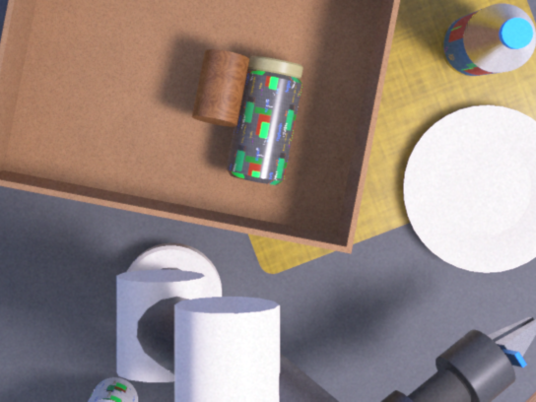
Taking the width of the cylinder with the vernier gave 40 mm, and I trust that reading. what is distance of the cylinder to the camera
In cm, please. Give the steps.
Physical size ≈ 4.0 cm (your figure)
Edge pixels: (198, 83), (242, 92)
Size in pixels = √((242 - 198)² + (92 - 83)²) = 45 px
Focal length ≈ 1120 px
Distance from the camera = focal length · physical size / size in pixels = 1120 · 4.0 / 45 = 99.6 cm
